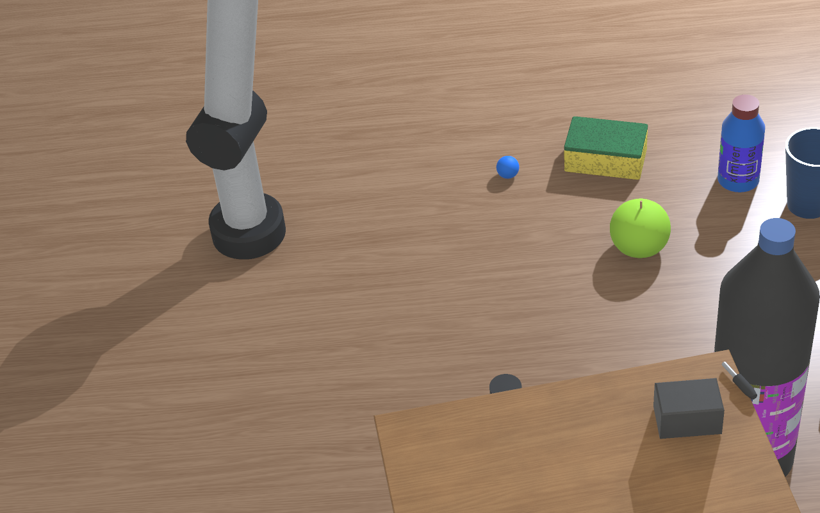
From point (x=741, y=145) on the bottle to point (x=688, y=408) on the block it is 67.8 centimetres.
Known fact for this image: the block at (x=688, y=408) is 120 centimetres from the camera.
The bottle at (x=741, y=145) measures 5 centimetres across.
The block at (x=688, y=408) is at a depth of 120 centimetres.
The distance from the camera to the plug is 124.5 centimetres.
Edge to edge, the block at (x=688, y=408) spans 5.3 centimetres.
